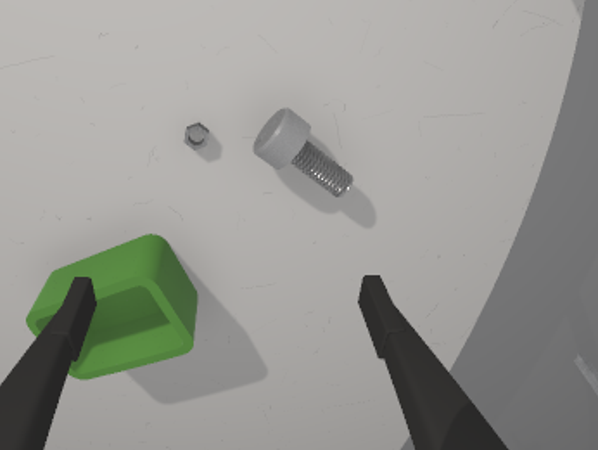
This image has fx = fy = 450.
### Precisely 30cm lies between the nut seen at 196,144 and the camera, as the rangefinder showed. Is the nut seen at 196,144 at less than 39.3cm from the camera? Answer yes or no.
yes

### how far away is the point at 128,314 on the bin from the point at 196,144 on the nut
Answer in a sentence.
From the point at 196,144 on the nut to the point at 128,314 on the bin it is 17.1cm.

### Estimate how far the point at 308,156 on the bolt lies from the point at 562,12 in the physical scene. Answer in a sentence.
As the crow flies, the point at 308,156 on the bolt to the point at 562,12 is 24.5cm.

